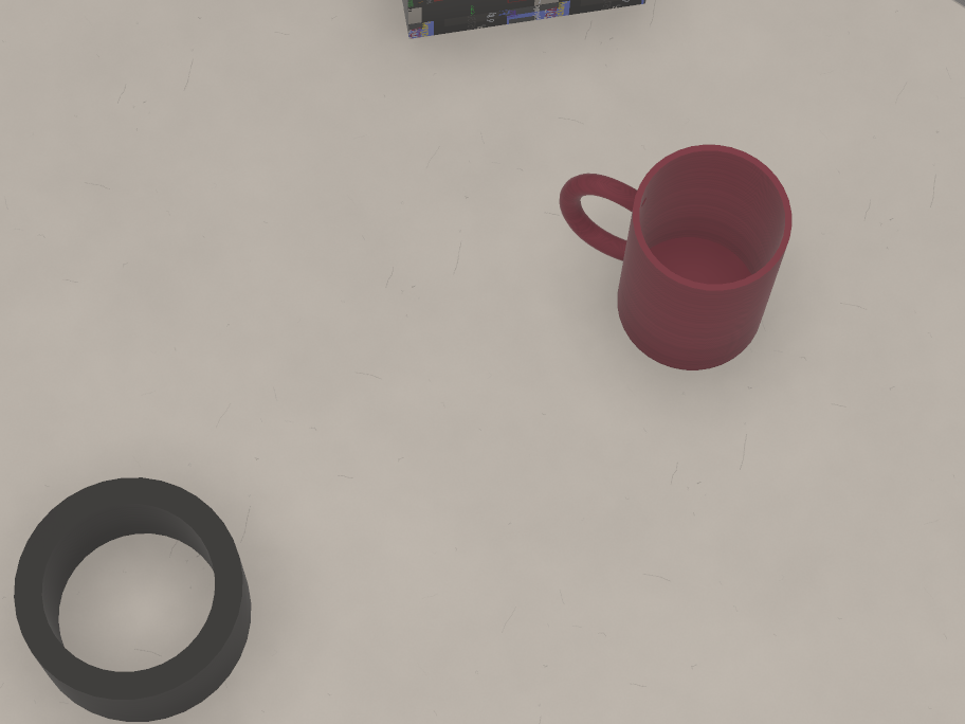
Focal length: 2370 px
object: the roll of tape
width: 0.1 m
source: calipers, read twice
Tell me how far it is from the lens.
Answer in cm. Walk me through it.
Physical size ~ 10.0 cm, as given
Edges: (35, 656), (234, 542)
Size in pixels = sqrt((234 - 35)**2 + (656 - 542)**2) = 229 px
Depth = focal length * physical size / size in pixels = 2370 * 10.0 / 229 = 103.5 cm
